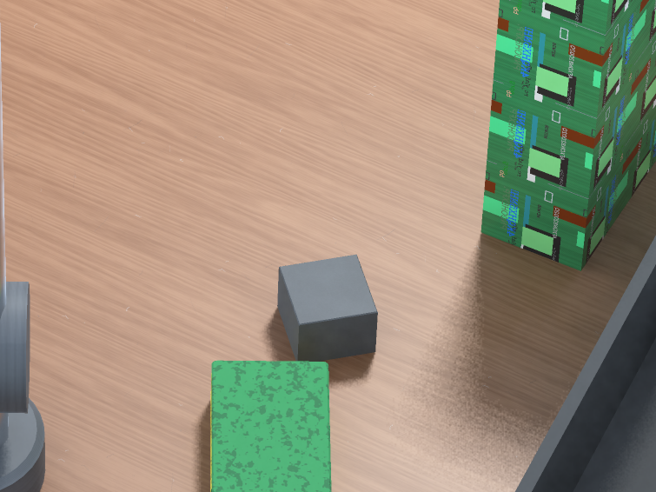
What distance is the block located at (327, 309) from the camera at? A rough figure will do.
About 2.5 m
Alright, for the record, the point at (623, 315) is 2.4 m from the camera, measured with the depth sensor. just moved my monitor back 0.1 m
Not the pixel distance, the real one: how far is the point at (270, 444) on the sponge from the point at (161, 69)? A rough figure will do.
About 0.3 m
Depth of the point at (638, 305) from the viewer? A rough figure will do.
About 2.4 m
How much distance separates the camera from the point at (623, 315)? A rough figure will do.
2.4 m
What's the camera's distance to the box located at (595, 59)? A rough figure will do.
About 2.4 m
